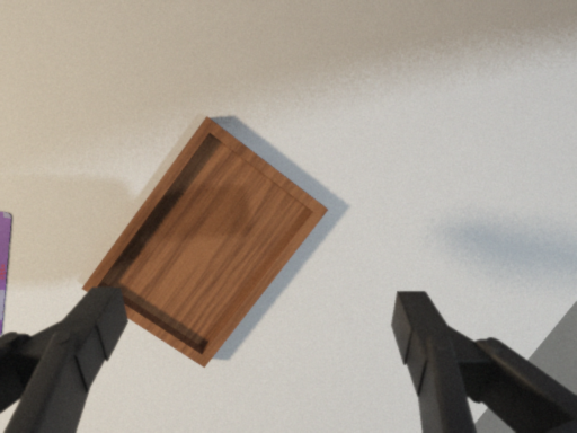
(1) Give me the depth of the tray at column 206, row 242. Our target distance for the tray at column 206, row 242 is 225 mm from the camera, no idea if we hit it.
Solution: About 264 mm from the camera.
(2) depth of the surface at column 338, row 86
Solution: 255 mm.
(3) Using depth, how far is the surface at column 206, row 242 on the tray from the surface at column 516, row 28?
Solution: I get 246 mm.
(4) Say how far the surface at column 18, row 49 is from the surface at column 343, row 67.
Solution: ~198 mm
